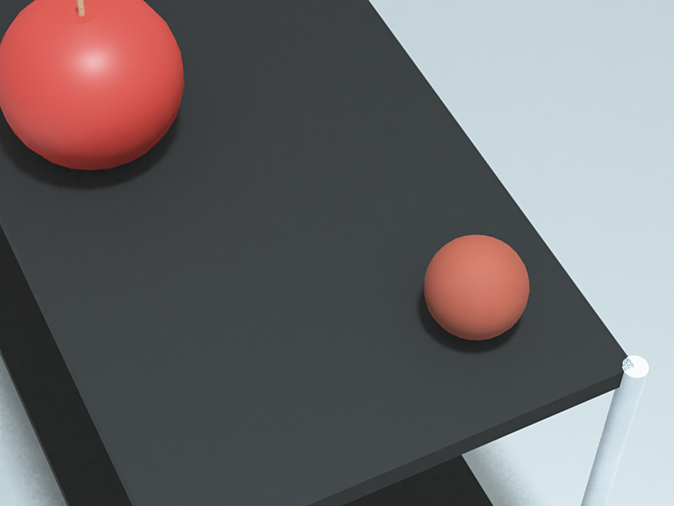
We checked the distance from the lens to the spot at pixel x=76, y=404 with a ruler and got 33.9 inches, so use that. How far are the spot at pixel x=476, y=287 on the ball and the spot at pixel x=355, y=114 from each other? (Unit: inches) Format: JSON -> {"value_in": 5.3}
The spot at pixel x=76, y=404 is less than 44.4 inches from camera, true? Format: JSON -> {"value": true}
